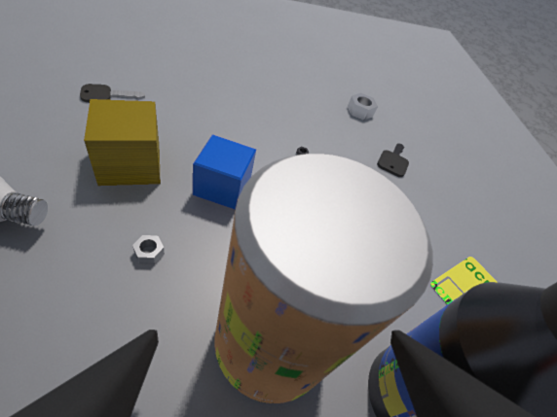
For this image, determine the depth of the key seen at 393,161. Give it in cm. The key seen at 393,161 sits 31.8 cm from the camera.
31.8 centimetres
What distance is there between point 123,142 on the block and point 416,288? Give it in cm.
around 19.2 centimetres
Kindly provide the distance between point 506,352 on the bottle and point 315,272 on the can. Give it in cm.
around 7.6 centimetres
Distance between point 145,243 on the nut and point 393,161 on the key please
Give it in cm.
around 22.4 centimetres
